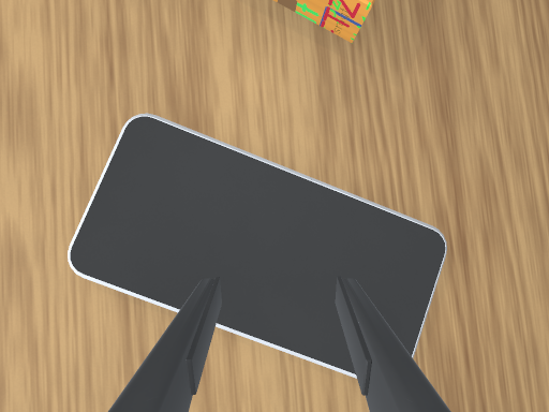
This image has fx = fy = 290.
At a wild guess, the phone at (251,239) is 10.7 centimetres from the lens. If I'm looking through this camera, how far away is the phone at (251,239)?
Its depth is about 12.5 centimetres.
